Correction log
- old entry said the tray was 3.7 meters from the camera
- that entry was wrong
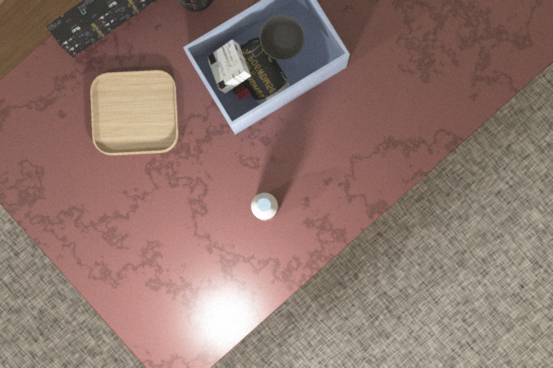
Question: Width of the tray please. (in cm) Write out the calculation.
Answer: Depth ≈ 338.3 cm
Edge pixels: (91, 114), (177, 110)
Apparent span = √((177 - 91)² + (114 - 110)²) = 86 px
Focal length ≈ 1460 px
True span = depth × apparent span / focal length = 338.3 × 86 / 1460 = 19.9 cm
